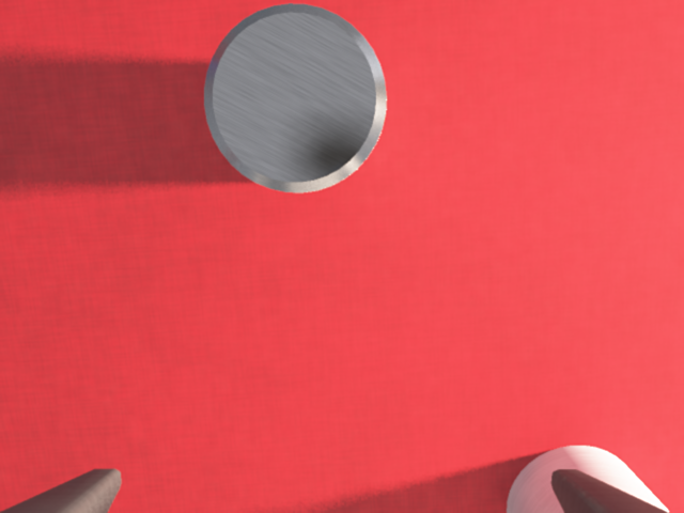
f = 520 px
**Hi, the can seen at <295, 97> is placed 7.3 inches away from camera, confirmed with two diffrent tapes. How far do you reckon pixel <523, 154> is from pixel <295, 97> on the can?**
6.9 inches

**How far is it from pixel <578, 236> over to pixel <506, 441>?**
5.5 inches

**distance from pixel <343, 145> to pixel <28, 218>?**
9 inches

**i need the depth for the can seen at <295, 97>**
7.3 inches

